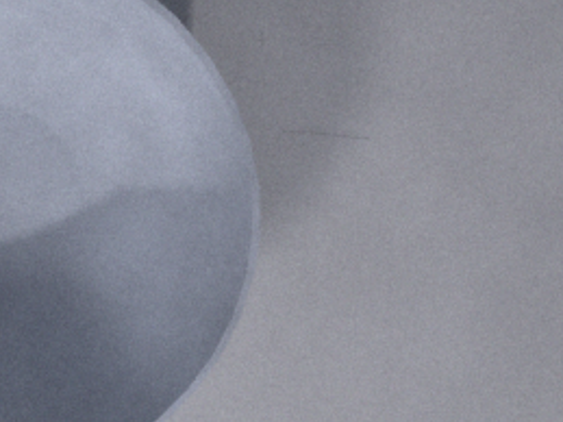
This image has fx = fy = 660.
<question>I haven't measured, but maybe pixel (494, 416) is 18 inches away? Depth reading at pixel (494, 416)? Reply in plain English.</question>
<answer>The camera is 15.3 inches from pixel (494, 416).</answer>
